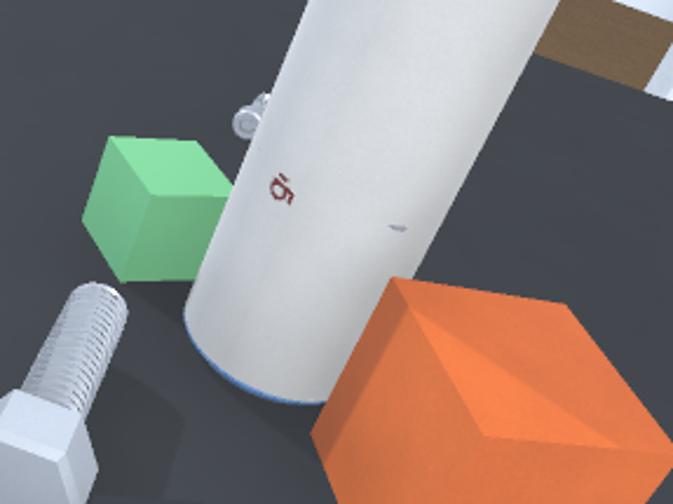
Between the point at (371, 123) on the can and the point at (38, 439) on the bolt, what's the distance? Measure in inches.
~3.9 inches

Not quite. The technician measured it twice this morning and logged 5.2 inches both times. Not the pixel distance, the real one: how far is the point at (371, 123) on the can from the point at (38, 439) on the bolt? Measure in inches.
5.2 inches

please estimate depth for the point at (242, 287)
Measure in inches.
~13.7 inches

